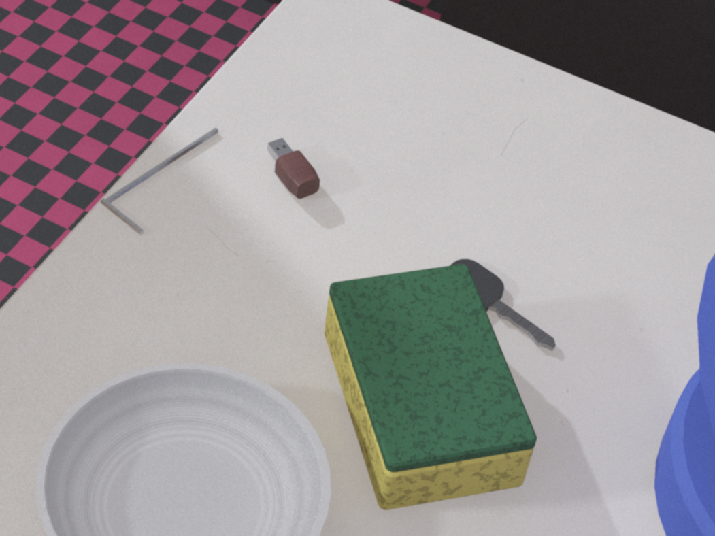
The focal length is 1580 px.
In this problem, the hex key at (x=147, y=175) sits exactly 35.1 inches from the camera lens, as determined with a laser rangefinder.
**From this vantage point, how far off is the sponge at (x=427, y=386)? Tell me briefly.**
The depth is 30.1 inches.

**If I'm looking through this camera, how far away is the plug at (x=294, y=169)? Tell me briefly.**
35 inches from the camera.

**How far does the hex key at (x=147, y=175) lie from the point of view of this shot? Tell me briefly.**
35.1 inches from the camera.

